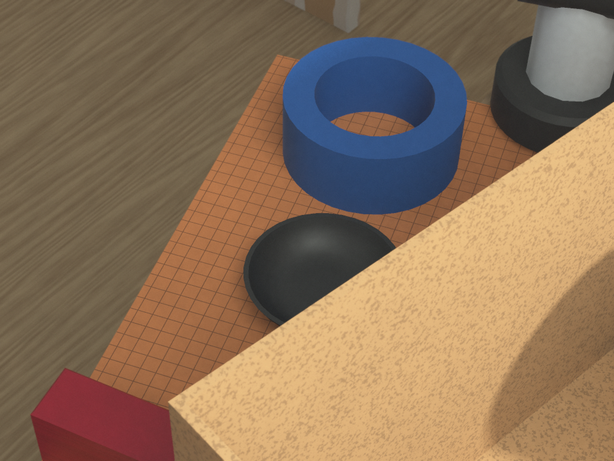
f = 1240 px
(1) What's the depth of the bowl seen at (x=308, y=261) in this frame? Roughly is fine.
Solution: 74 centimetres.
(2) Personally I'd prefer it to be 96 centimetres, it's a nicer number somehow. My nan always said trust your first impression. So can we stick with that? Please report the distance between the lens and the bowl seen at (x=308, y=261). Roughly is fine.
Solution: 74 centimetres.
